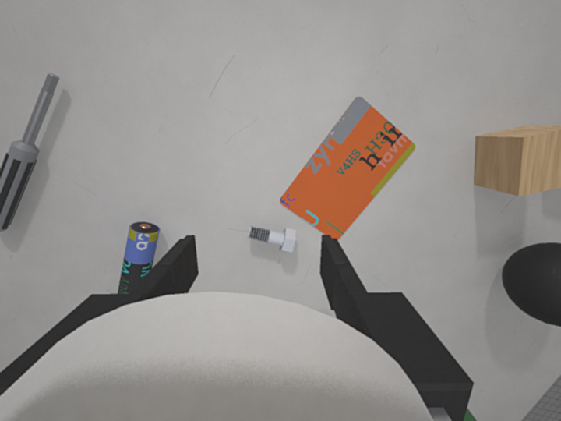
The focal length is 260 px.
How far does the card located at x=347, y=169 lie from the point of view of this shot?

~0.174 meters

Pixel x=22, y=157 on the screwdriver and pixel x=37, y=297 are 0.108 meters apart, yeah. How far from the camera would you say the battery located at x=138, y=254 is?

~0.165 meters

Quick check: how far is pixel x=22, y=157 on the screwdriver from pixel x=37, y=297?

0.108 meters

